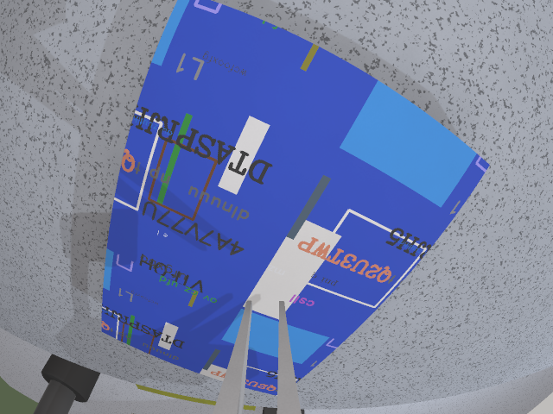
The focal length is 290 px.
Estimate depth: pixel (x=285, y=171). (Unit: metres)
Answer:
0.129 meters
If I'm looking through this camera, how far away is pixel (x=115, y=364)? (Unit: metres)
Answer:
0.268 meters
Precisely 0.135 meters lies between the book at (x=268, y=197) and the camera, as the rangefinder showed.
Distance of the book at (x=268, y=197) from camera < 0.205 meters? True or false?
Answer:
true
